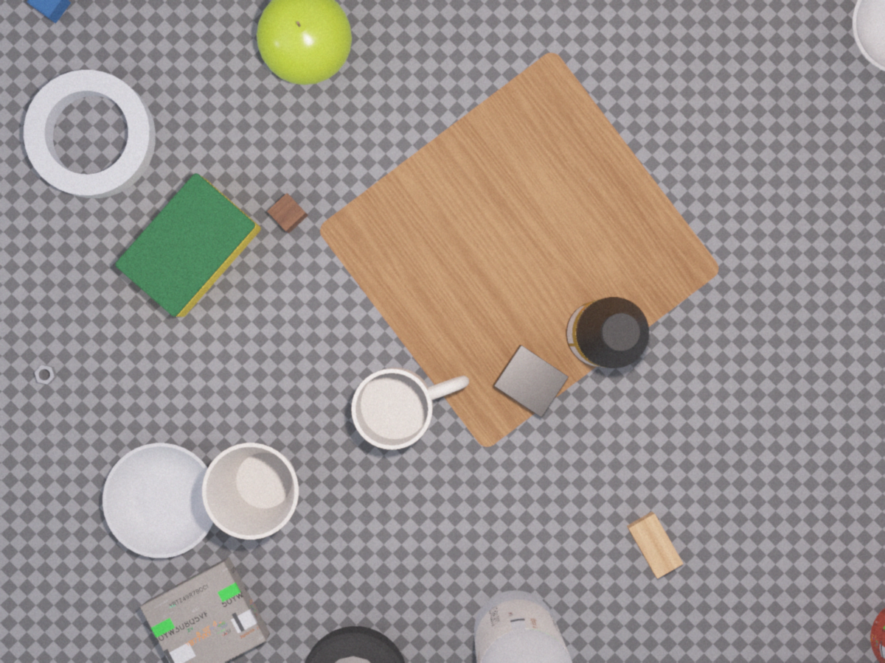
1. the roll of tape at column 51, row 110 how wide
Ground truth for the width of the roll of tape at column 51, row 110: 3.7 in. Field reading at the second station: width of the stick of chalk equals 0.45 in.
3.7 in
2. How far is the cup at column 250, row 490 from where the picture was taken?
Around 34.9 in
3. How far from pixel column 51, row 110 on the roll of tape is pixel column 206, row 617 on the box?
Around 15 in
